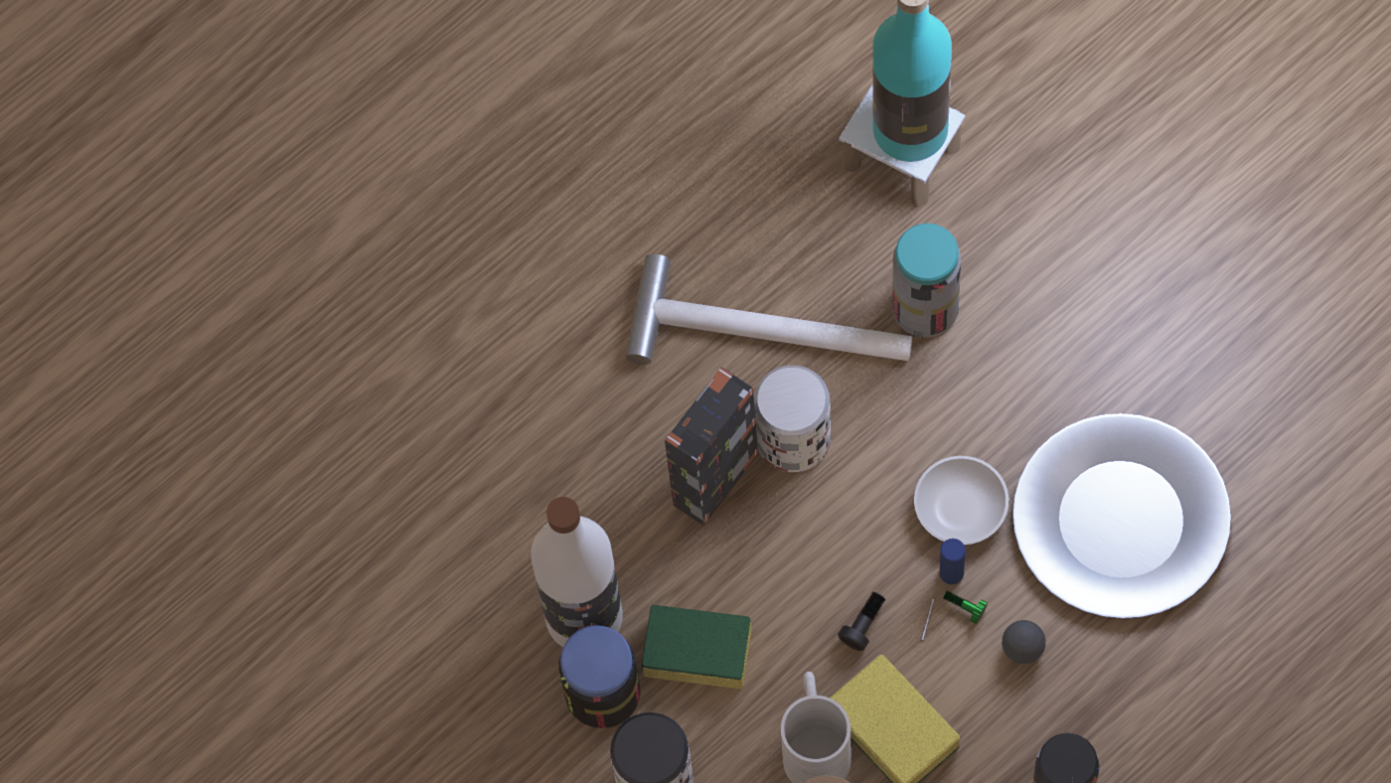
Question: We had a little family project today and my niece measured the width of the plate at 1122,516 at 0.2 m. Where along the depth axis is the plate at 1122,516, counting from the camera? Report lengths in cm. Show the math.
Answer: Physical span ≈ 20.0 cm (given)
Edges: (1013, 516), (1230, 516)
Span in pixels = 1230 − 1013 = 217 px
Focal length ≈ 4210 px
Distance from the camera = focal length × physical span ÷ span in pixels = 4210 × 20.0 ÷ 217 = 388.0 cm
